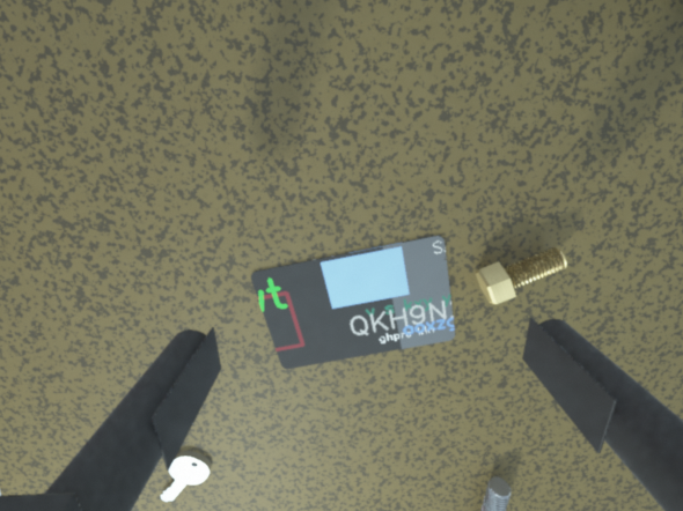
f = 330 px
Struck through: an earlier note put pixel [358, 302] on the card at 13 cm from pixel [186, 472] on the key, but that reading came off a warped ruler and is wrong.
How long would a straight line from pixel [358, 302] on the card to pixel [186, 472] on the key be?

14.2 cm.

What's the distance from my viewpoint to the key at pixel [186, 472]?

19 cm.

